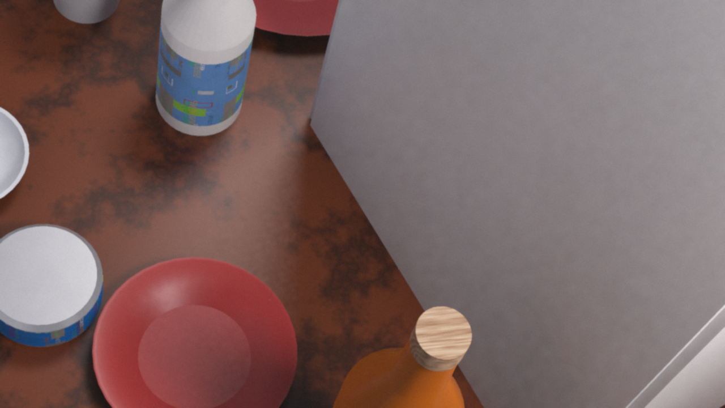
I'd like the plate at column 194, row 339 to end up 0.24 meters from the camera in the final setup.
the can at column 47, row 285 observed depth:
0.997 meters
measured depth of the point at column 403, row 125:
0.978 meters
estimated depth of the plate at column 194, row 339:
1.029 meters
